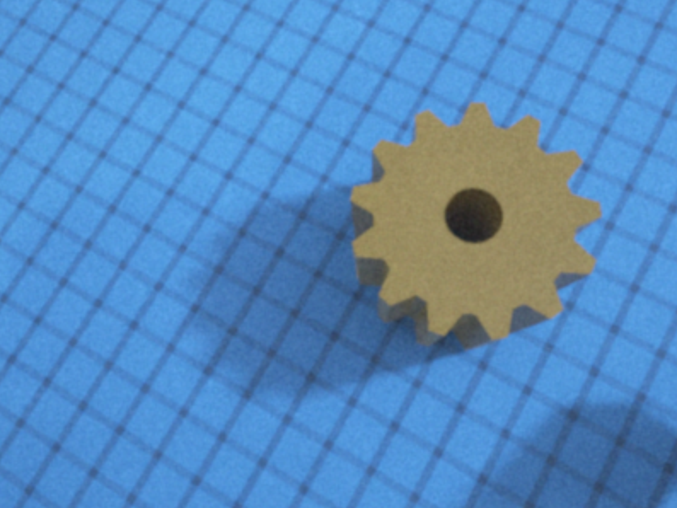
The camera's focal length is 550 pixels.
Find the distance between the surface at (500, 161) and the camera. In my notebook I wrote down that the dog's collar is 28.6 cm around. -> 7.7 cm
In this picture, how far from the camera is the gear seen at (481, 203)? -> 8.1 cm
